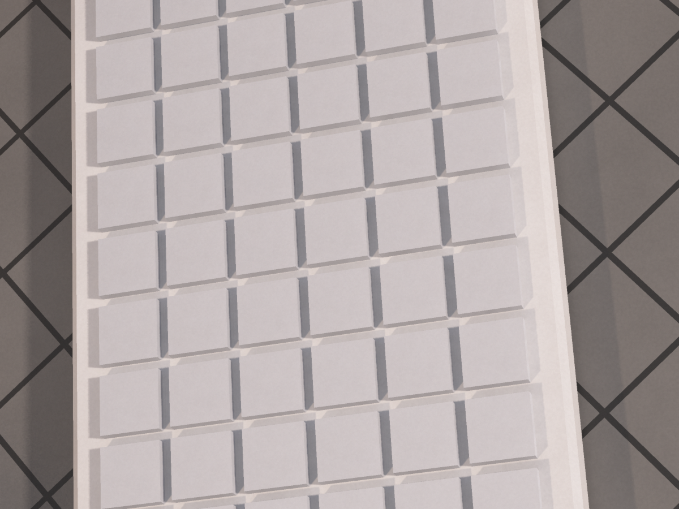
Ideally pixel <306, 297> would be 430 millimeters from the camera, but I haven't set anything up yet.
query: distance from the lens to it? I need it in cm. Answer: 49.6 cm
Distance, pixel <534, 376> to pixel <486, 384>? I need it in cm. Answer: 1.2 cm
